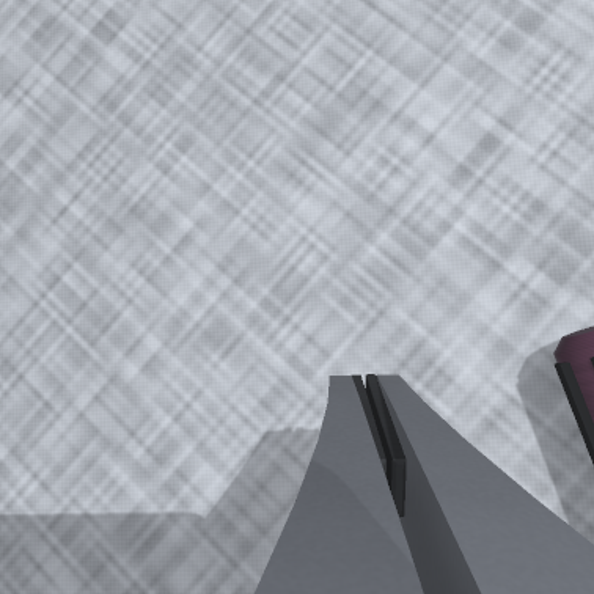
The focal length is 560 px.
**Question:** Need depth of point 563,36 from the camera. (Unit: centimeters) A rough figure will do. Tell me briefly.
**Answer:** The z-distance from the camera to point 563,36 is 15 centimeters.

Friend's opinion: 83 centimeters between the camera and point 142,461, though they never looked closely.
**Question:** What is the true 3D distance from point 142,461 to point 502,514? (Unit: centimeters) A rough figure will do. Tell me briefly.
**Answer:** A string stretched from point 142,461 to point 502,514 would measure 11 centimeters.

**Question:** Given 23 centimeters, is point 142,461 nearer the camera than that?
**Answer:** yes

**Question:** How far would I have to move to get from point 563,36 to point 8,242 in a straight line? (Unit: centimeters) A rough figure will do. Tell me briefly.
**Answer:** As the crow flies, point 563,36 to point 8,242 is 16 centimeters.

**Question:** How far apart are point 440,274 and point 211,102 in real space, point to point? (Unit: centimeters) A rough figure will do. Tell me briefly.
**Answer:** As the crow flies, point 440,274 to point 211,102 is 8 centimeters.

